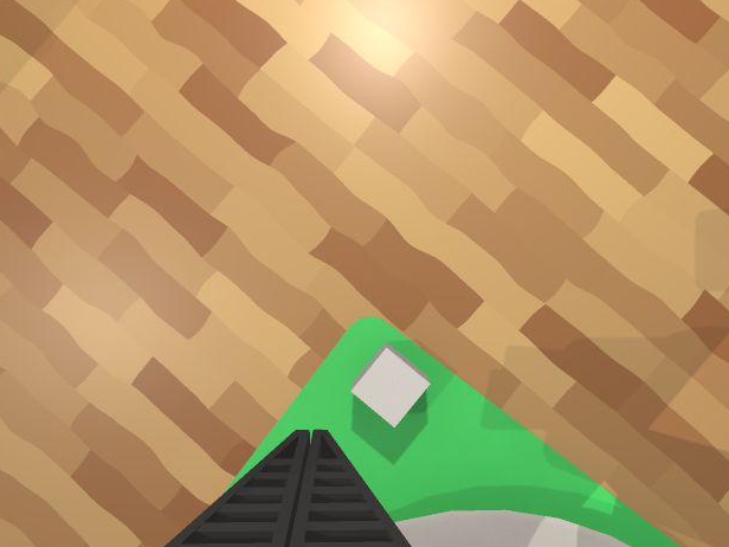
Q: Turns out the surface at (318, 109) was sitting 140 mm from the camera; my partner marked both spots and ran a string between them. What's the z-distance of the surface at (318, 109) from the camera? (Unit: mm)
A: 140 mm.
